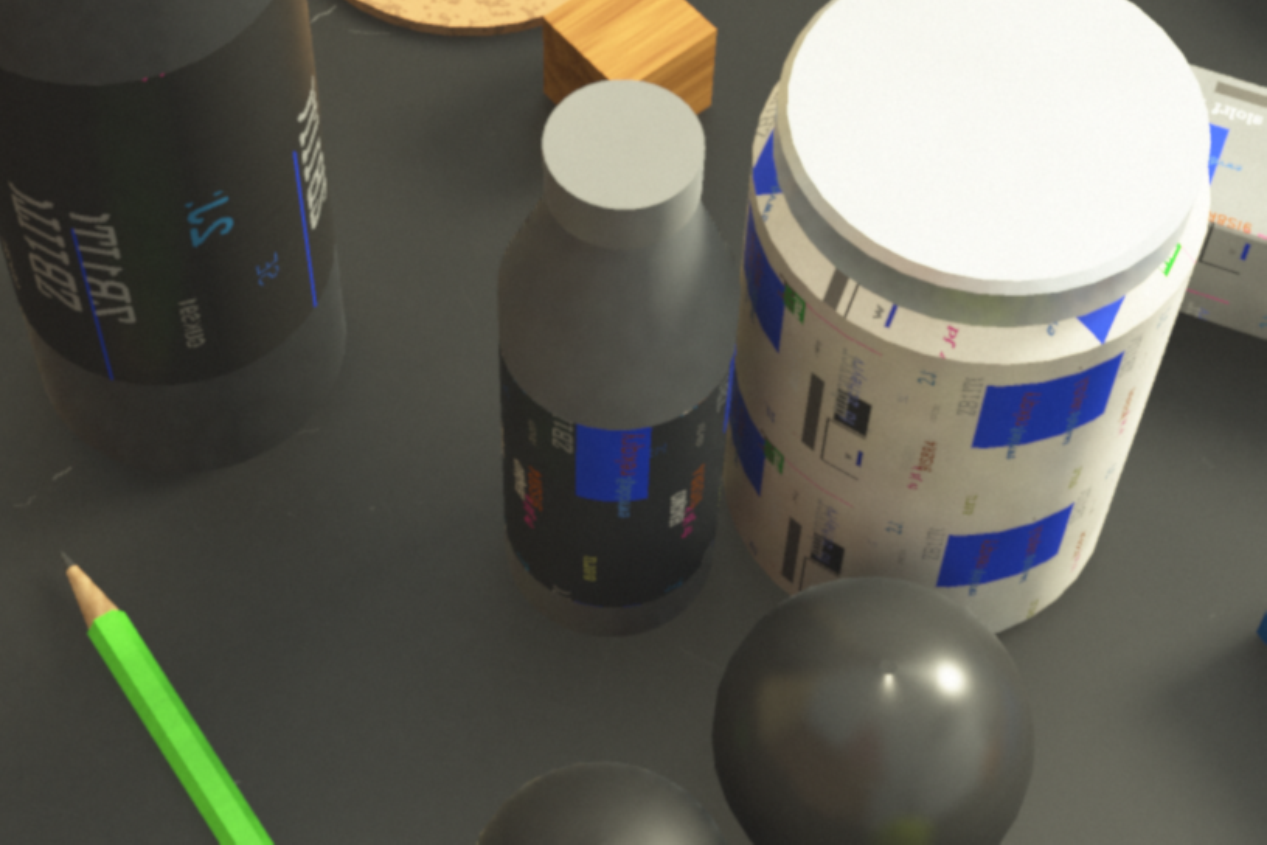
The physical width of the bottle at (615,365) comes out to 0.047 m.
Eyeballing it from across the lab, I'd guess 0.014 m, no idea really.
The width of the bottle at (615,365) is 0.047 m.
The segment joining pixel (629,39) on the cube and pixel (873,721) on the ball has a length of 0.208 m.
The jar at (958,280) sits 0.486 m from the camera.
